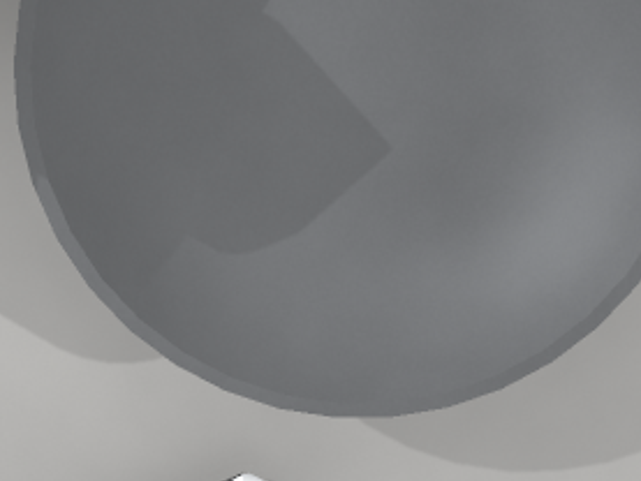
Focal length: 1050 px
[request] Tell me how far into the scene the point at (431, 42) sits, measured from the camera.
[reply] The point at (431, 42) sits 20.6 cm from the camera.
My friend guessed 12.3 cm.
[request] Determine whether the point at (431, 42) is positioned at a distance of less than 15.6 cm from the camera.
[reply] Nope
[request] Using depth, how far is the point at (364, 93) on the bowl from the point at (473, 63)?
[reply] As the crow flies, the point at (364, 93) on the bowl to the point at (473, 63) is 2.2 cm.
